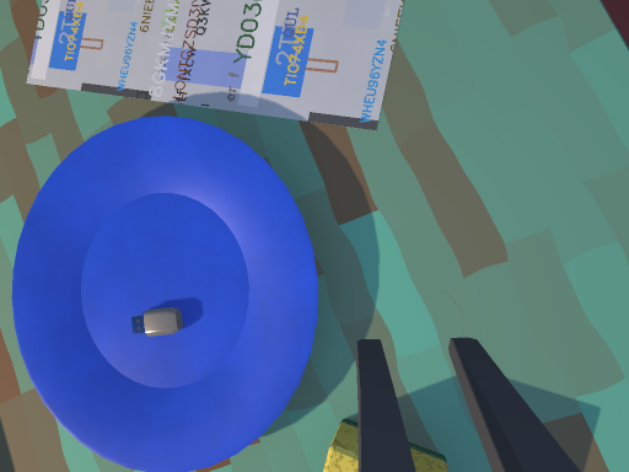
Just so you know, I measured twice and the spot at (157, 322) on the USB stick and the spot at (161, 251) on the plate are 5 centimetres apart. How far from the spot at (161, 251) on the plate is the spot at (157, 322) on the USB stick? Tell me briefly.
I get 5 centimetres.

